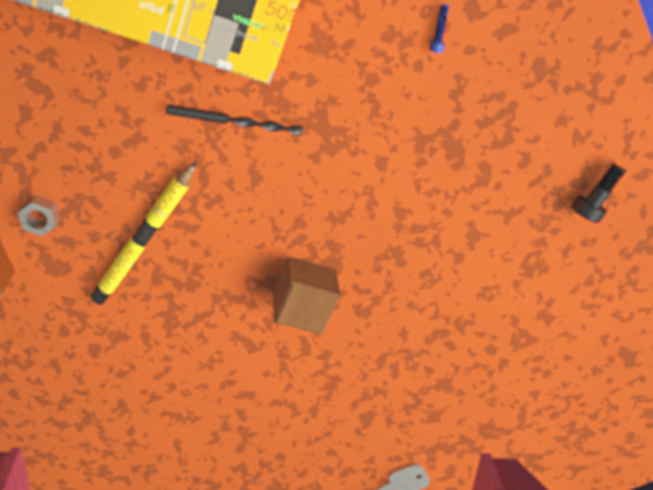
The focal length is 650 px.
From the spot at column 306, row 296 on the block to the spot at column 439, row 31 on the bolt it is 0.14 meters.
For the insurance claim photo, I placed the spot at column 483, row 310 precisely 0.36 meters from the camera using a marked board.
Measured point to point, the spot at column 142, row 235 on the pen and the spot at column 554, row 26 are 0.21 meters apart.
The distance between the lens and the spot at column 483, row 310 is 0.36 meters.
